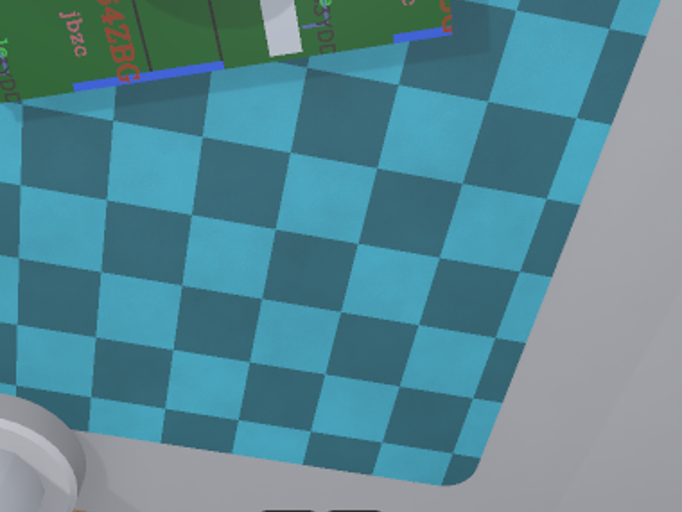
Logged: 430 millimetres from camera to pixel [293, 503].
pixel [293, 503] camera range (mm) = 430
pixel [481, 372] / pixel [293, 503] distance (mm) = 127
